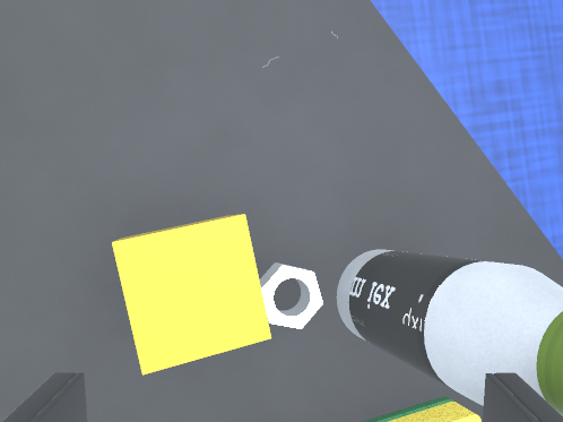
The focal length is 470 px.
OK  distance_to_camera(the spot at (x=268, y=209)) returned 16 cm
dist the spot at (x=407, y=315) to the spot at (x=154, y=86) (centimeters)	10
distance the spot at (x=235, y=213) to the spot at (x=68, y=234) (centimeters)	5
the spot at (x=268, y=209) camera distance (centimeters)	16
